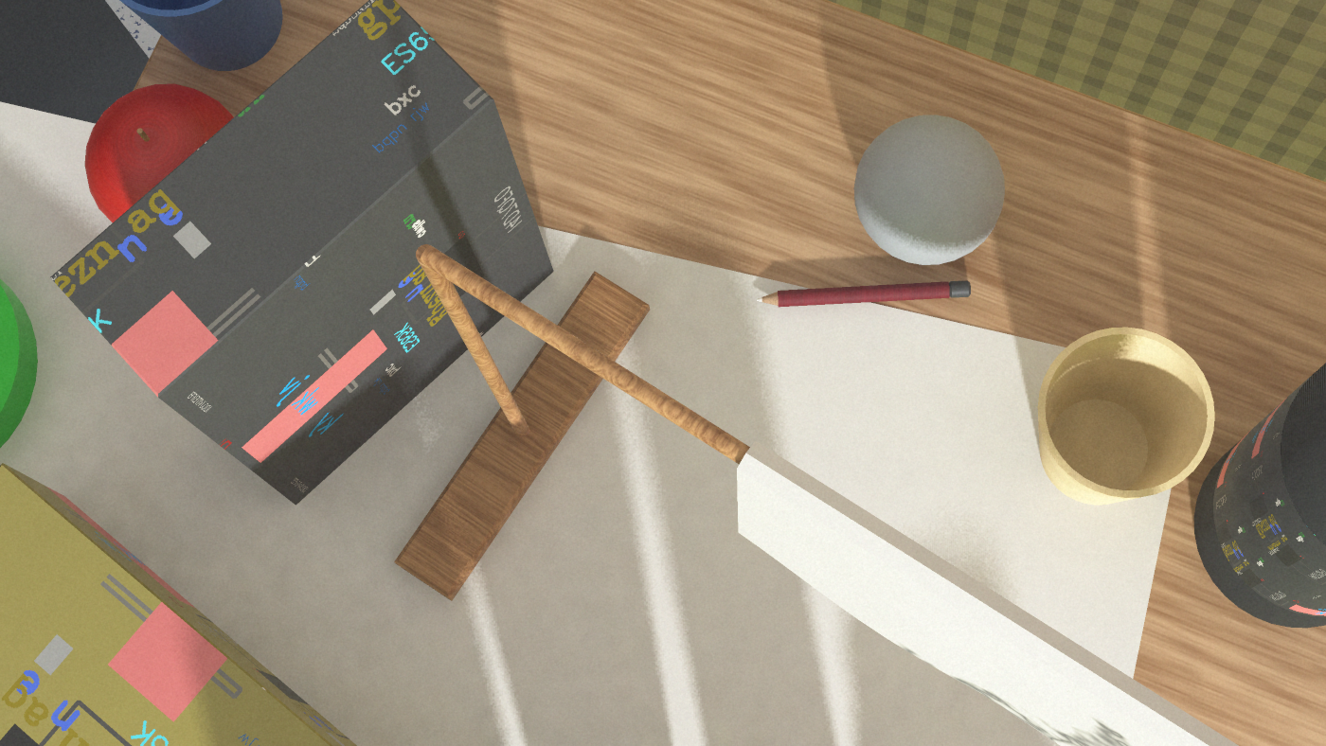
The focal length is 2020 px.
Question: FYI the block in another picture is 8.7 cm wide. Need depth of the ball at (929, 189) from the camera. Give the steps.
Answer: True size: about 6.5 cm
Endpoints: (854, 189), (1004, 189)
Size in the image = 1004 - 854 = 150 px
Distance = focal length * true size / size in the image = 2020 * 6.5 / 150 = 87.5 cm
